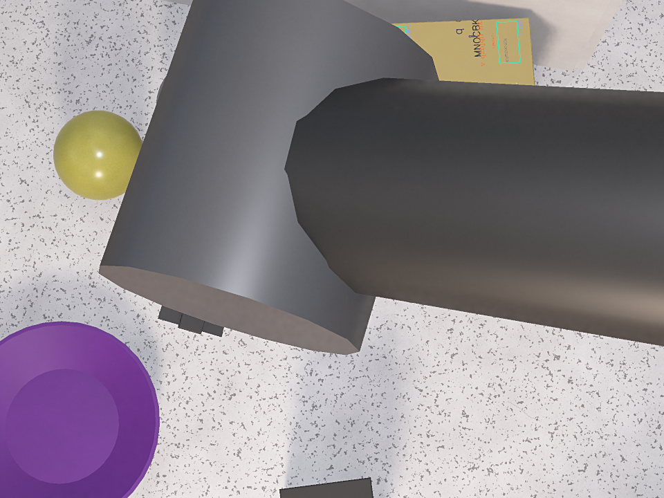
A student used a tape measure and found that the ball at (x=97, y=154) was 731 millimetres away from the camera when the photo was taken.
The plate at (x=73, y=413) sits 750 millimetres from the camera.
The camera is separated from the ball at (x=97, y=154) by 731 millimetres.
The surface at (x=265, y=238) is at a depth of 367 millimetres.
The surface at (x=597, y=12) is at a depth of 708 millimetres.
